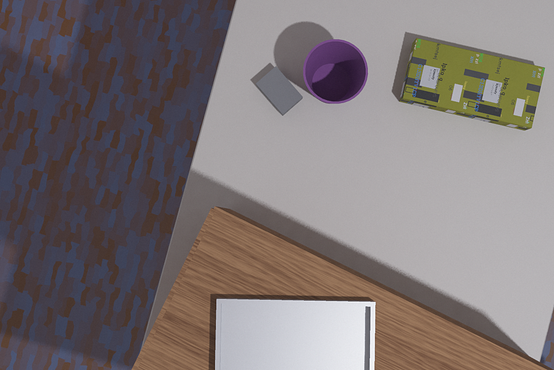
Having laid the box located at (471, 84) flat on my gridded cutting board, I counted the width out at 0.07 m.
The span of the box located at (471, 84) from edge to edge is 0.07 m.
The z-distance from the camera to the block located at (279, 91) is 0.98 m.
